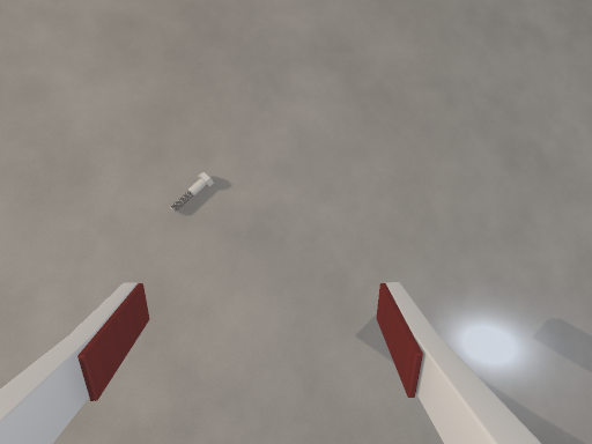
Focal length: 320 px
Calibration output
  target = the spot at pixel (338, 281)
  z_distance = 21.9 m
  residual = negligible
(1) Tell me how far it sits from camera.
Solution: Roughly 21.9 centimetres. The 21.9 m figure must have the wrong number or unit.
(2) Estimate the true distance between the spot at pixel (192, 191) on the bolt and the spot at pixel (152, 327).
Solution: I get 8.7 centimetres.
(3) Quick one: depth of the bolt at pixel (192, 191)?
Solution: It's 20.8 centimetres away.
